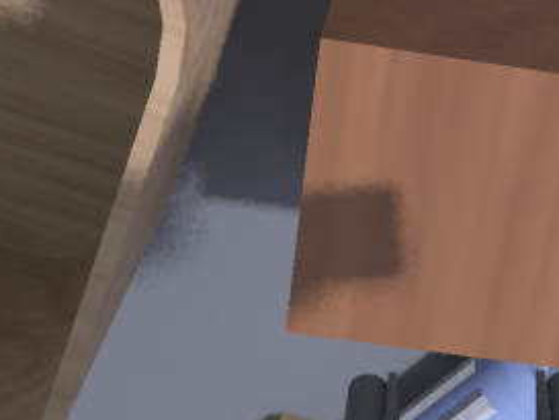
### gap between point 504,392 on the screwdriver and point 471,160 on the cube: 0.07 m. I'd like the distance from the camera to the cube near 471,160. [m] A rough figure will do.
The camera is 0.15 m from the cube near 471,160.

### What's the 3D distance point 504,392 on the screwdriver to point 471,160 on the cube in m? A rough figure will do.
That's given as 0.07 m.

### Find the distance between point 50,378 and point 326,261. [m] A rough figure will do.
I get 0.05 m.

